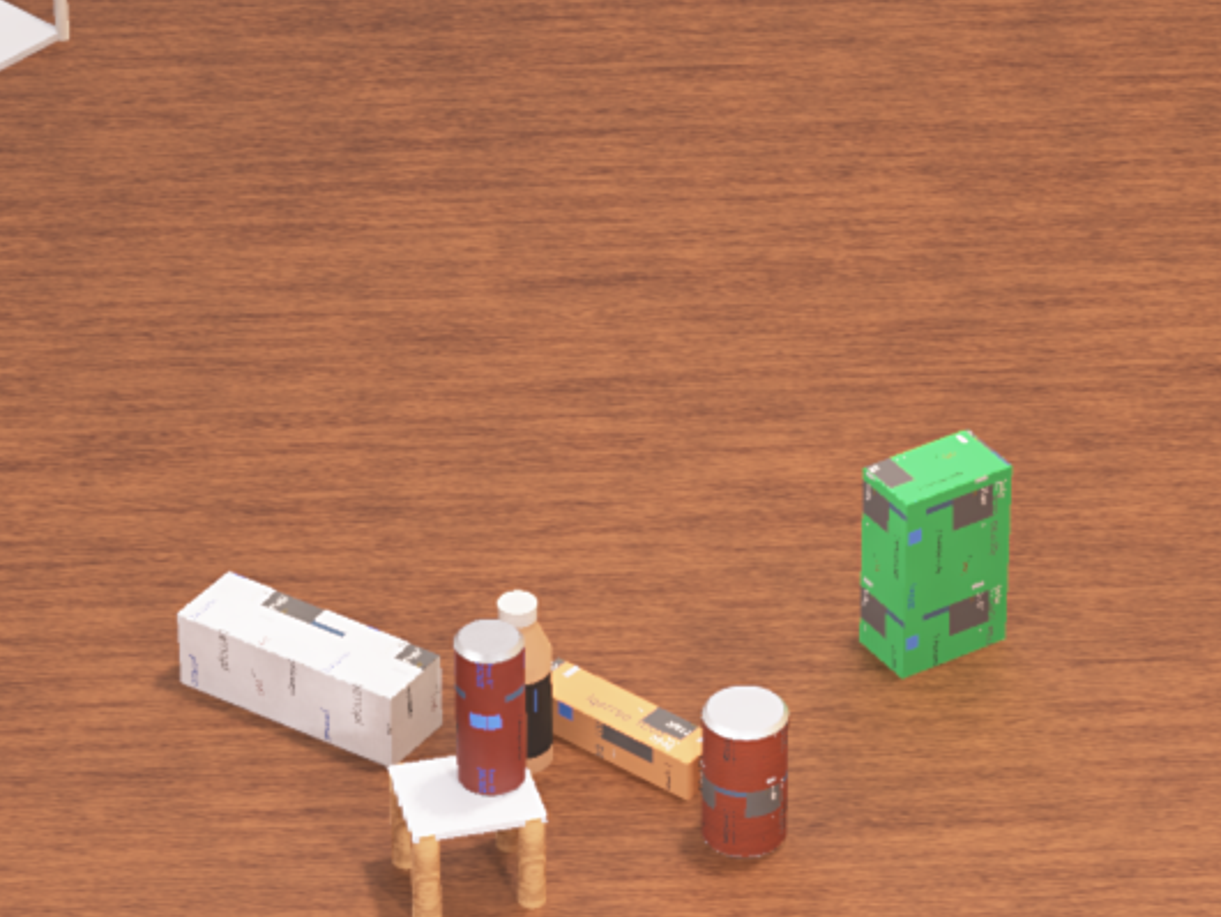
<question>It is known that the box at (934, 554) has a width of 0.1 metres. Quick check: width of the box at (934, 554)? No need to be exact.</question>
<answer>0.1 metres</answer>
